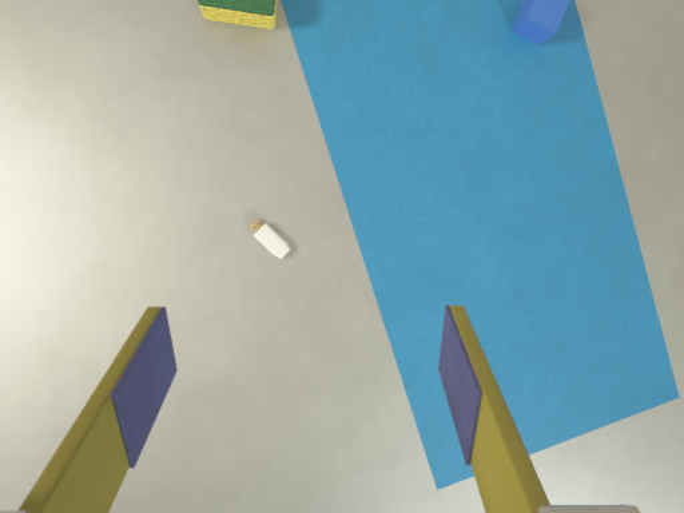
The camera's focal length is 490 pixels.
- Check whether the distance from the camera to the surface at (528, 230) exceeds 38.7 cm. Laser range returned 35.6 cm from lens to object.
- No
